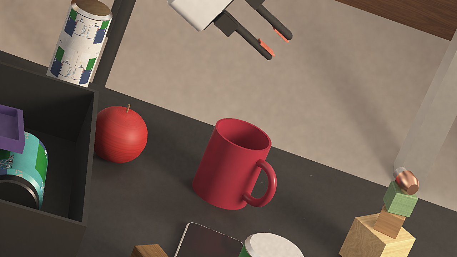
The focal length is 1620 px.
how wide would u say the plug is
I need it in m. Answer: About 0.02m
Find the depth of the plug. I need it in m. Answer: About 1.87m
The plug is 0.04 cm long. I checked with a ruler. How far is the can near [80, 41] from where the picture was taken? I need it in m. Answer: About 1.96m
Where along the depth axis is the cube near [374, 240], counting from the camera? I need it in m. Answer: About 1.89m
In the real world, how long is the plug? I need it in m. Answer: I think there's been a mix-up: it looks like 0.04m, not 0.04 cm.
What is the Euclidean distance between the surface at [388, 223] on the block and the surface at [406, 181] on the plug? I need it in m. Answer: About 0.06m
